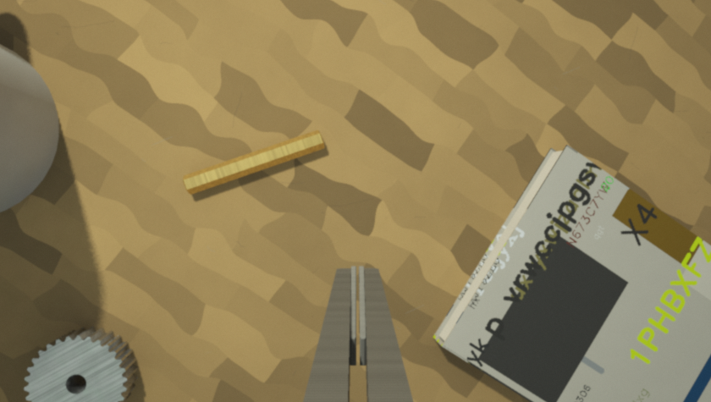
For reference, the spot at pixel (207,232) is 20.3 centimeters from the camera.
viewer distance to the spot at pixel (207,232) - 20.3 centimeters
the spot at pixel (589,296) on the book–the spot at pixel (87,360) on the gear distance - 20.6 centimeters
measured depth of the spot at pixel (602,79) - 22.3 centimeters
